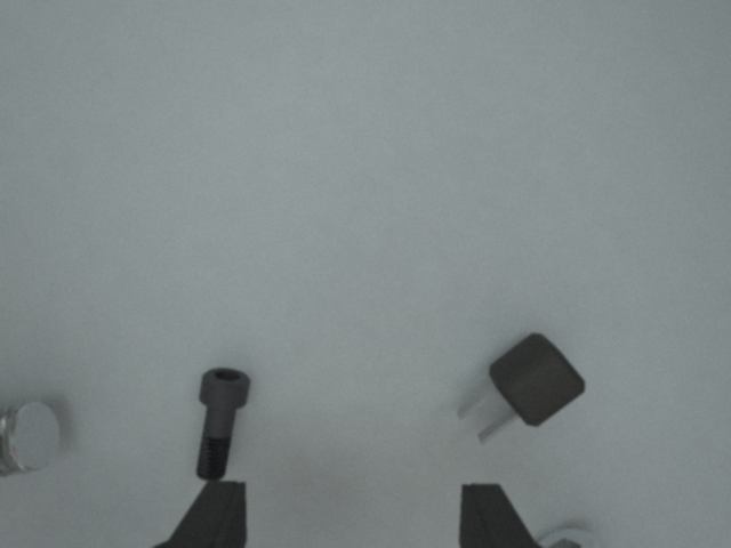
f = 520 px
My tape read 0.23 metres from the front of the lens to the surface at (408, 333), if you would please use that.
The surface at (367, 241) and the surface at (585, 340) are 0.1 metres apart.
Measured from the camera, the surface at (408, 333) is 0.23 metres away.
